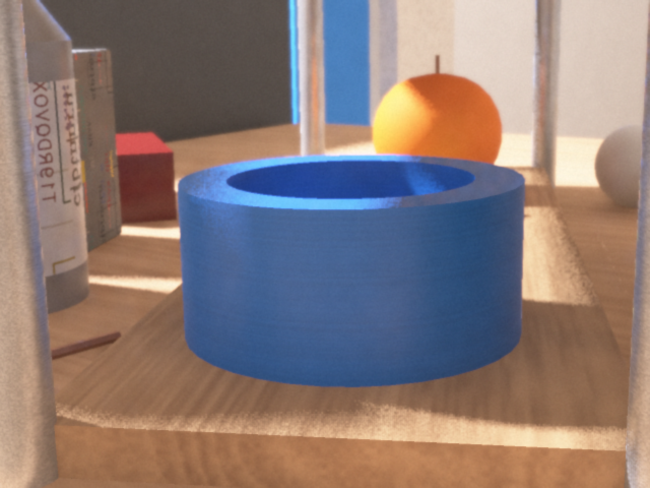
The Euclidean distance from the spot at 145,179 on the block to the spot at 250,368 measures 301 mm.
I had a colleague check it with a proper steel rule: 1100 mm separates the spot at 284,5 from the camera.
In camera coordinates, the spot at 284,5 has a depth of 1100 mm.
